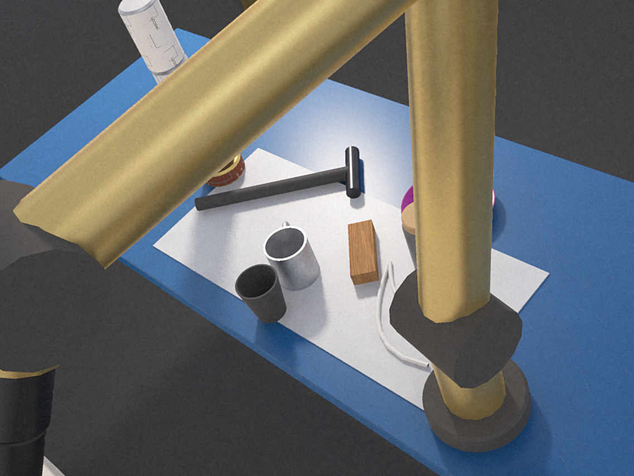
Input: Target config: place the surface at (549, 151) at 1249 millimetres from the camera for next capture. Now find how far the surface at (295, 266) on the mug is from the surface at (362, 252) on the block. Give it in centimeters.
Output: 11.2
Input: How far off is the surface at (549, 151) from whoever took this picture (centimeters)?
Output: 260.1
